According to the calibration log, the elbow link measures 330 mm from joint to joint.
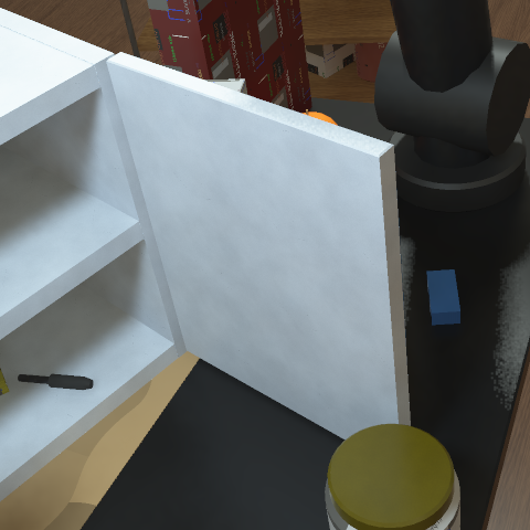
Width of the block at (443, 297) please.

25 mm

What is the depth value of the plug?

782 mm

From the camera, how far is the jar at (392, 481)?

585 mm

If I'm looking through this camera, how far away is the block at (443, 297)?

822 mm

